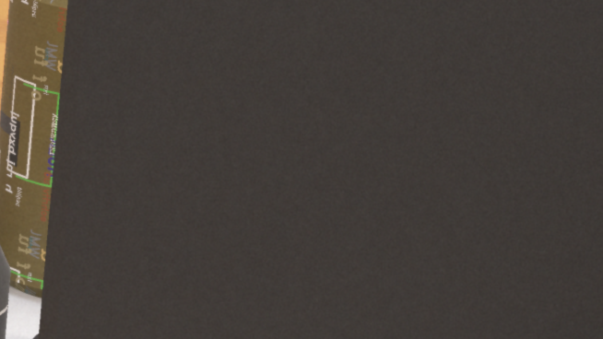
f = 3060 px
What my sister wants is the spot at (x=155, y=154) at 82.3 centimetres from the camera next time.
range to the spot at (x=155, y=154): 80.6 centimetres
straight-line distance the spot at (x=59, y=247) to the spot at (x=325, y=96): 9.1 centimetres
